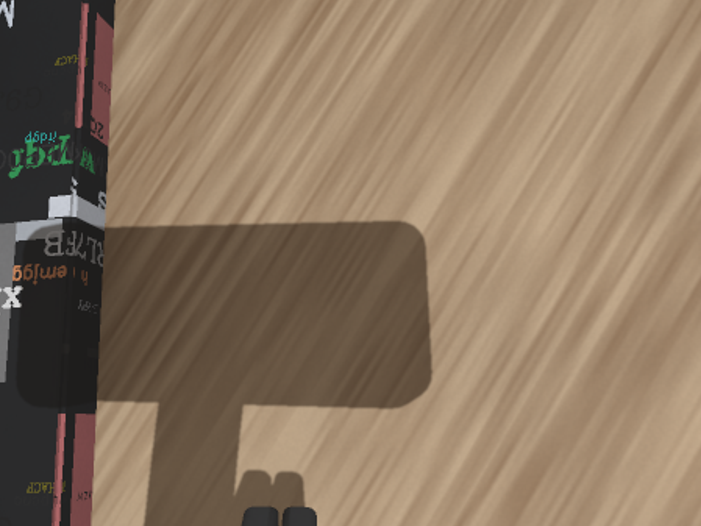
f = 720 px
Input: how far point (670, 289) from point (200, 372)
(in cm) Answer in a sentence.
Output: The vector from point (670, 289) to point (200, 372) has a length of 9.4 centimeters.
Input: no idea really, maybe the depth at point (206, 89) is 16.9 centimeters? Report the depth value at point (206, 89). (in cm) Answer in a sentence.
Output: Point (206, 89) sits 16.3 centimeters from the camera.
